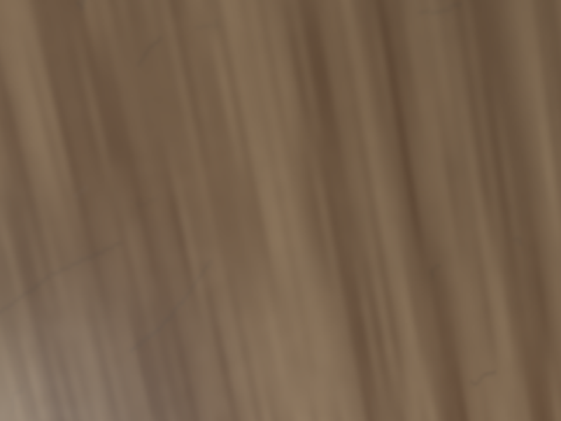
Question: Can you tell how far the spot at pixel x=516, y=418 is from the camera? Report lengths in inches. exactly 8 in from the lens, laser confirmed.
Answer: 8 in.

